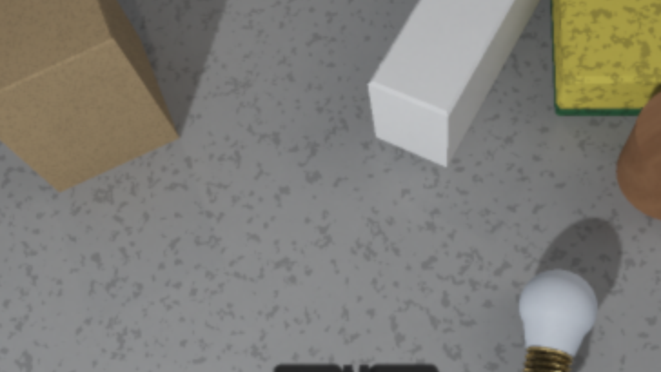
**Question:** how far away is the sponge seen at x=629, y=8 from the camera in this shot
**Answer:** About 325 mm

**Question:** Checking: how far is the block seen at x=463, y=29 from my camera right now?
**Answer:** About 311 mm

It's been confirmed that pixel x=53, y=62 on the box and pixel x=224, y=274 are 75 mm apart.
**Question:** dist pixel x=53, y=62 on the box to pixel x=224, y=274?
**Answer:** 75 mm

